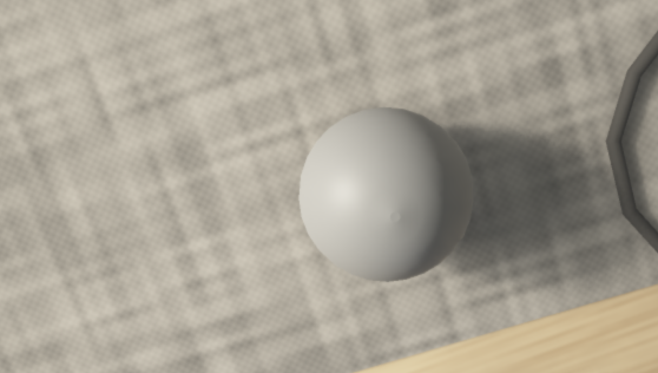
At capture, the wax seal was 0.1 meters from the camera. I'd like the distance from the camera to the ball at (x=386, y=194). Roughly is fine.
0.14 meters.
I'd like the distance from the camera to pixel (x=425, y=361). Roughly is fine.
0.19 meters.
